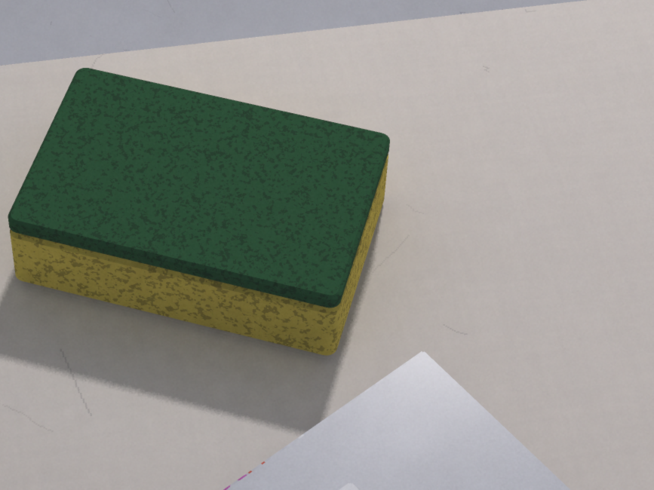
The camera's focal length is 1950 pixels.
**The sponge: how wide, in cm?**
7.3 centimeters

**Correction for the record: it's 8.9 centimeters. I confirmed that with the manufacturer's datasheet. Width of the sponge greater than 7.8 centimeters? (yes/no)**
yes

